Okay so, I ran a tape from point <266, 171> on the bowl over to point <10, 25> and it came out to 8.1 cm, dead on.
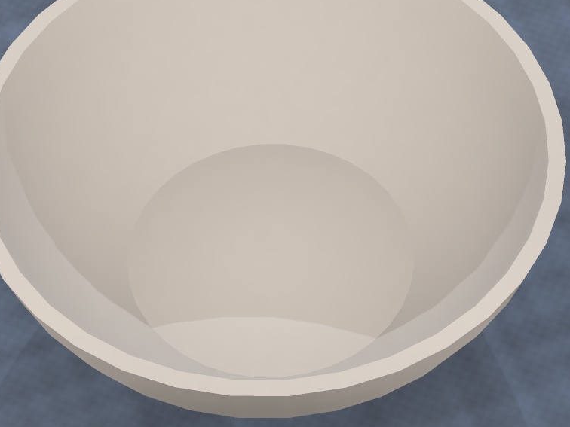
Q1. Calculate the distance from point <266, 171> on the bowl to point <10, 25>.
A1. 8.1 cm

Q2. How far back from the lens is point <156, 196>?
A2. The camera is 40.9 cm from point <156, 196>.

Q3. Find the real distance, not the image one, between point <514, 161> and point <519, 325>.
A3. 3.7 cm

